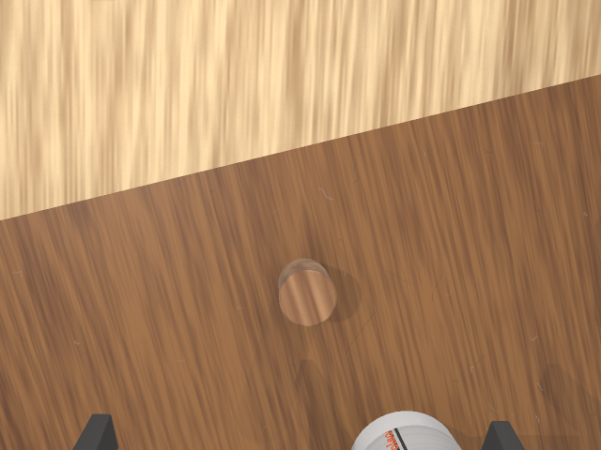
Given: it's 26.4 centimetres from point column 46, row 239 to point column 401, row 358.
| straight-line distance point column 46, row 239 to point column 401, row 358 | 26.4 centimetres |
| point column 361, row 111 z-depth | 33.4 centimetres |
